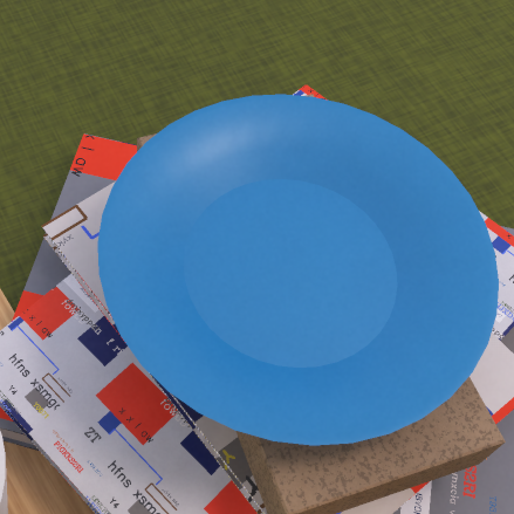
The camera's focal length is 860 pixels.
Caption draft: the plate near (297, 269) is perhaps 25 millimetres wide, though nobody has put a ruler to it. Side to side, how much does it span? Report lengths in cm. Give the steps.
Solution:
Distance: about 30.0 cm
Edge pixels: (102, 213), (493, 325)
Span in pixels = sqrt((493 - 102)^2 + (325 - 213)^2) = 407 px
Actual span = distance * span in pixels / focal length = 30.0 * 407 / 860 = 14.2 cm
